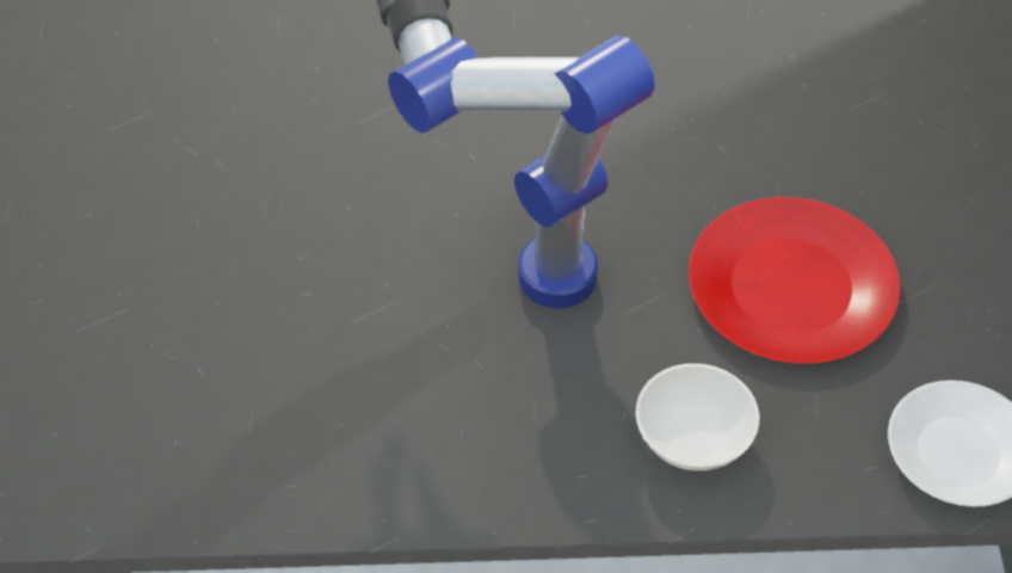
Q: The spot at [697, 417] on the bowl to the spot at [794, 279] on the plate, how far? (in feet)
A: 0.8 feet
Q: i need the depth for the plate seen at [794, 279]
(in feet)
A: 6.8 feet
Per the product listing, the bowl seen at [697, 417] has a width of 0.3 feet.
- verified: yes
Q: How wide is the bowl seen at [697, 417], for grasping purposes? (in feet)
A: 0.3 feet
